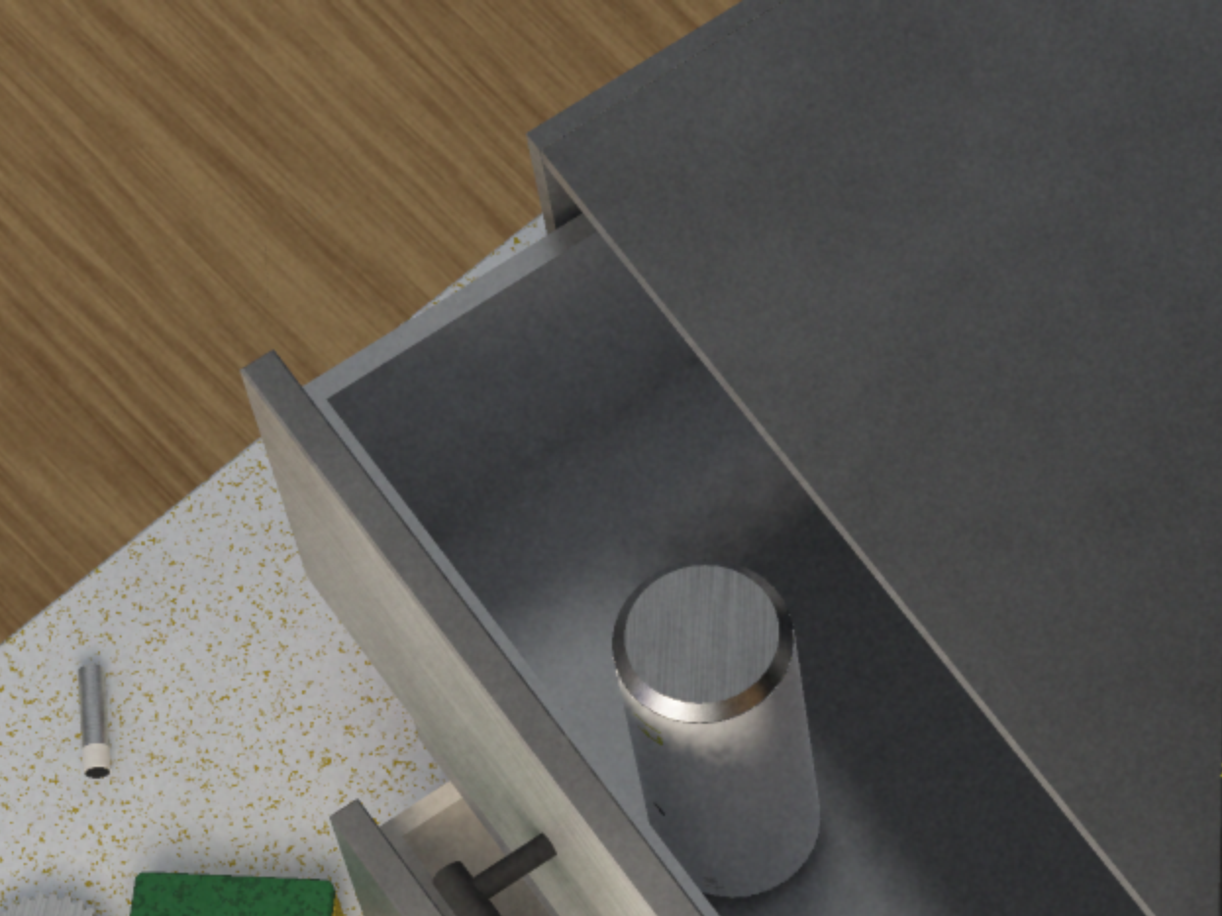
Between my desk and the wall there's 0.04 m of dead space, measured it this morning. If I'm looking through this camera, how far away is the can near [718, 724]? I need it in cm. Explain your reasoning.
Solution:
Physical size ≈ 5.2 cm
Endpoints: (632, 747), (805, 710)
Size in pixels = √((805 − 632)² + (747 − 710)²) = 177 px
Focal length ≈ 5280 px
Depth = focal length × physical size ÷ size in pixels = 5280 × 5.2 ÷ 177 = 155.1 cm
